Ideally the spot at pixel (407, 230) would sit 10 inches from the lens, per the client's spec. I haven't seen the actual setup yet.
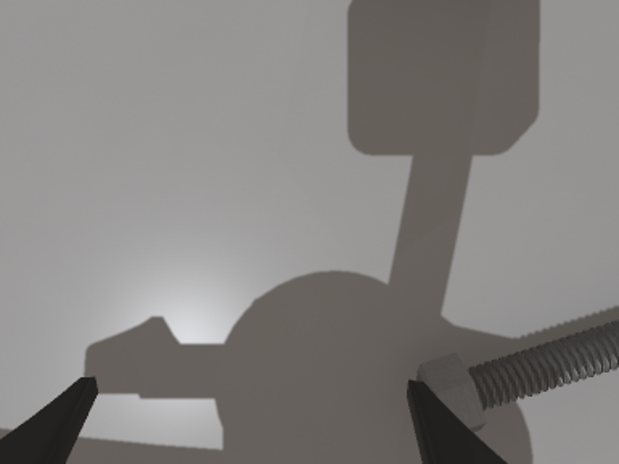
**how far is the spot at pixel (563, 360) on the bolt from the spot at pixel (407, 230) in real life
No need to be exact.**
approx 2 inches

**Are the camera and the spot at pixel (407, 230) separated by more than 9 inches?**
No

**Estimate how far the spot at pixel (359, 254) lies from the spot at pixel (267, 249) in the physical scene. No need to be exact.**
Estimated: 1 inch.

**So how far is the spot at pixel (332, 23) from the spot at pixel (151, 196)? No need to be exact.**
Around 3 inches.

